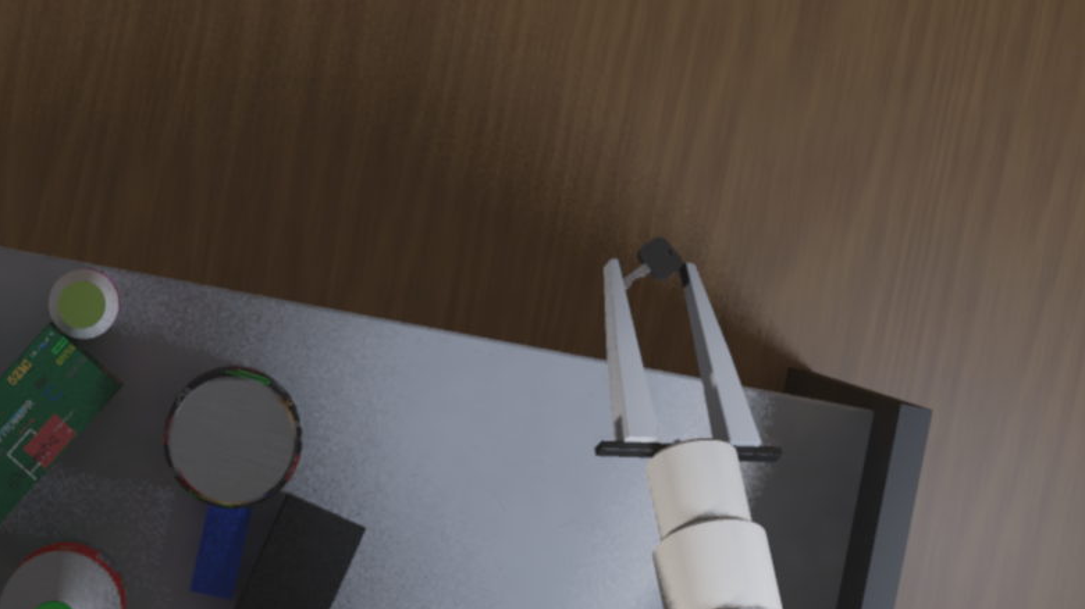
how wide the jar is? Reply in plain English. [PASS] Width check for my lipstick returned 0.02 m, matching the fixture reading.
The width of the jar is 0.09 m.
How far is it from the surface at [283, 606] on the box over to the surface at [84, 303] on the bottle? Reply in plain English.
The Euclidean distance from the surface at [283, 606] on the box to the surface at [84, 303] on the bottle measures 0.25 m.
